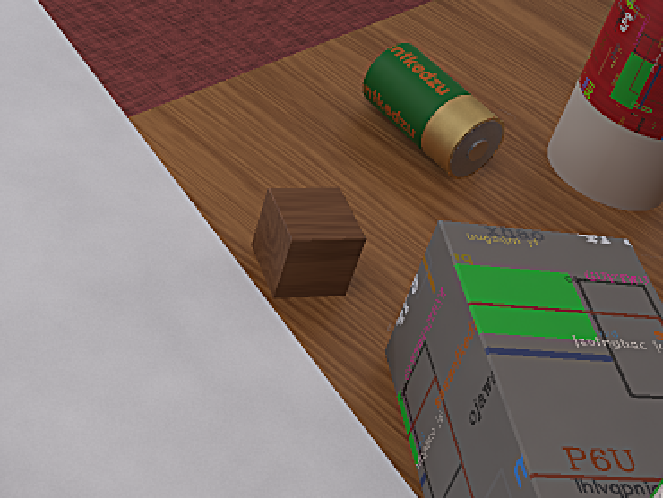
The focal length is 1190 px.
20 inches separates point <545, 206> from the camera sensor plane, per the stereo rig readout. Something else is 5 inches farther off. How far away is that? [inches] 25 inches.
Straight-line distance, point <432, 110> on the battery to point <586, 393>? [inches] Approx. 7.6 inches.
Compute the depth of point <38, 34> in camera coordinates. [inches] Approx. 19.9 inches.
